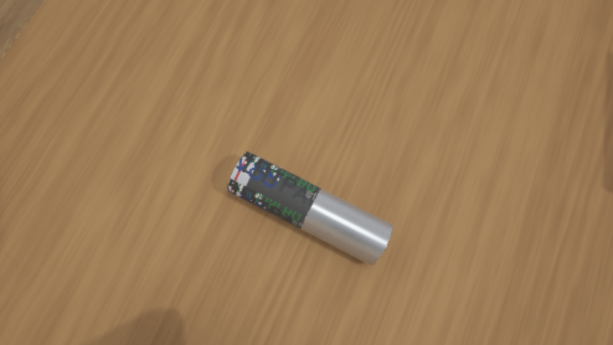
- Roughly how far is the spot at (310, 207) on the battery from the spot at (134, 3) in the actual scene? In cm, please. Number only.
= 13.2
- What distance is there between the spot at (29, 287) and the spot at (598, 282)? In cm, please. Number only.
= 22.9
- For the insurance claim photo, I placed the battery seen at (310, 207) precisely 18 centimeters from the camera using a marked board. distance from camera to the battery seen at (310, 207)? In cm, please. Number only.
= 18
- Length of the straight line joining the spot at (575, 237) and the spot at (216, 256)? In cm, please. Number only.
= 15
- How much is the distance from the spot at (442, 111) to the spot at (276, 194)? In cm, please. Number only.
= 9
